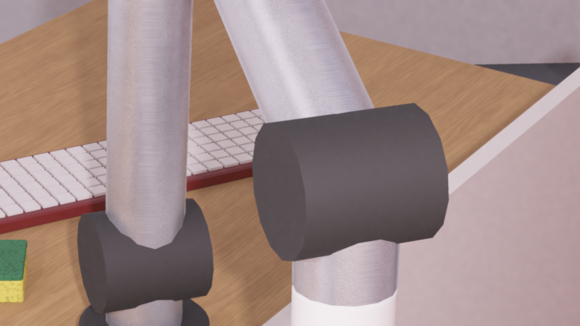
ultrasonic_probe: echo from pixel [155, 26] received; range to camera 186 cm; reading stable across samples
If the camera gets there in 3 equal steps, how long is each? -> 62 cm
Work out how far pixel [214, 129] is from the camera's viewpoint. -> About 263.6 cm
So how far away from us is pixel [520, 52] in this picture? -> About 634.3 cm
